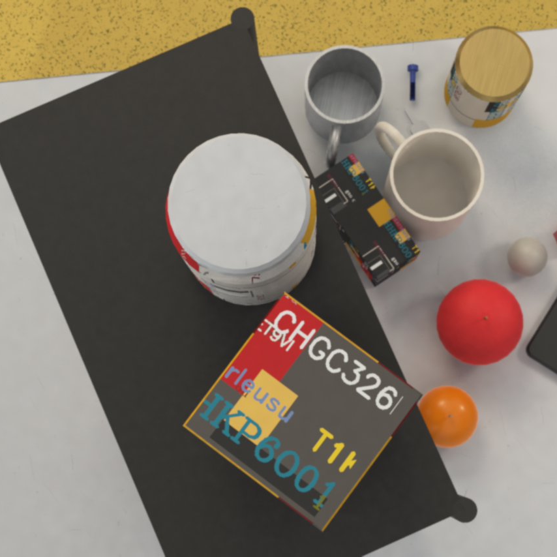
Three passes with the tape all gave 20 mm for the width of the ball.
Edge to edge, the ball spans 20 mm.
